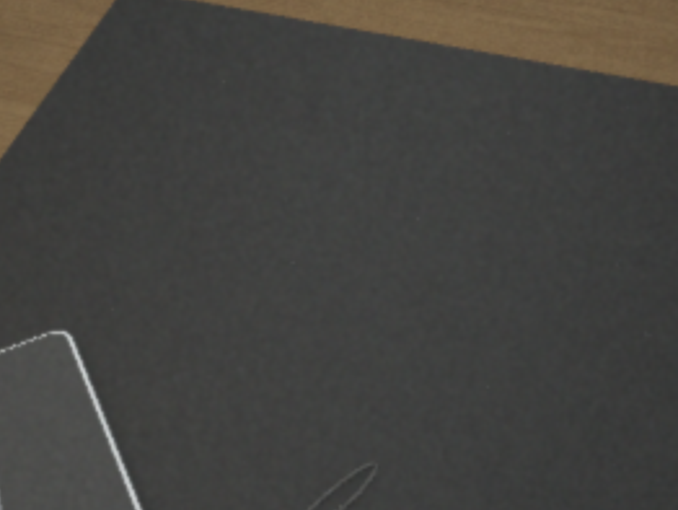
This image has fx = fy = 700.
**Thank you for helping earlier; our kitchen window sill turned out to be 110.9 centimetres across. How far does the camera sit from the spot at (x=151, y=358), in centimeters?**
43.6

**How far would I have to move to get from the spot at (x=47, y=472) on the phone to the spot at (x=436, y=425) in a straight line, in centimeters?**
22.5

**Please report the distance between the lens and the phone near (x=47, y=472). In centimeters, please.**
37.7

